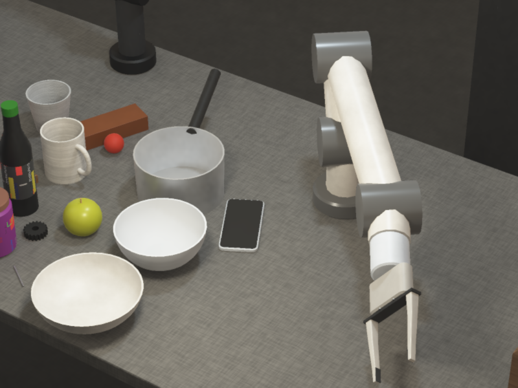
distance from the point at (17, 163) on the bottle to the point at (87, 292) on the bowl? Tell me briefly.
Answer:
Close to 0.29 m.
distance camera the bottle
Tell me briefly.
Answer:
2.6 m, roughly.
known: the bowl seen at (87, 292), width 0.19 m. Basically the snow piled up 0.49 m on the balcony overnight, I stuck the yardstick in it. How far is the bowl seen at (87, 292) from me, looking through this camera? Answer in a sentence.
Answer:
It's 2.54 m away.
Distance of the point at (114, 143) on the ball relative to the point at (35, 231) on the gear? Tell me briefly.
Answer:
Straight line: 0.28 m.
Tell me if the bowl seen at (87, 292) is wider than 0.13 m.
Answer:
Yes
